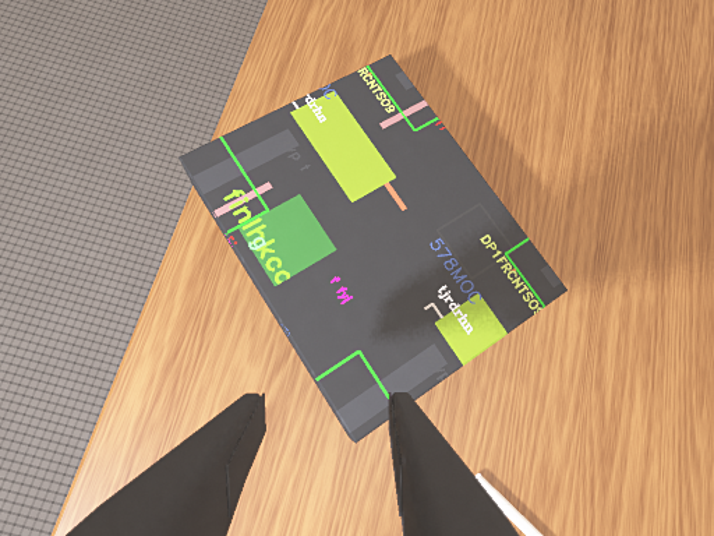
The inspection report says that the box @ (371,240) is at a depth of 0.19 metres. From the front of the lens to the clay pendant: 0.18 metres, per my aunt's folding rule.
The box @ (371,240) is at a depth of 0.19 metres.
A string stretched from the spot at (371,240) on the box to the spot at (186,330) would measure 0.09 metres.
